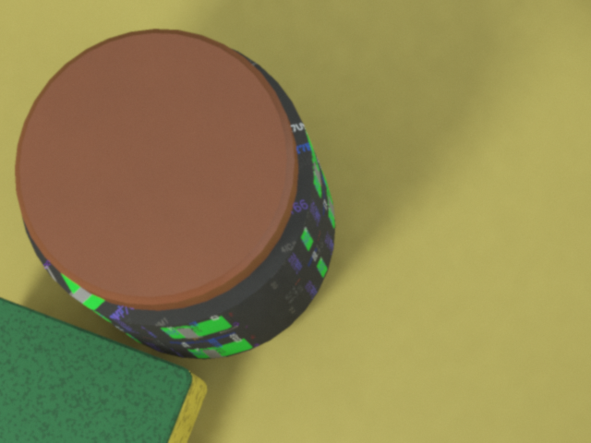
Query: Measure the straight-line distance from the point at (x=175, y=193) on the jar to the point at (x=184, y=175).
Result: 0.2 inches
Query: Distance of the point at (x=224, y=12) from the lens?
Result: 25.5 inches
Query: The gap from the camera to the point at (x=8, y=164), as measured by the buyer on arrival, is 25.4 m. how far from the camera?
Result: 25.4 m can't be right. It looks like about 25.4 inches.
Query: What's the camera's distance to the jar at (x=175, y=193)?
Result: 20.7 inches
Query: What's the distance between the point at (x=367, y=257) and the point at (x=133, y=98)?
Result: 5 inches
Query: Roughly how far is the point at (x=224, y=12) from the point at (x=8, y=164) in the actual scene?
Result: 3.7 inches
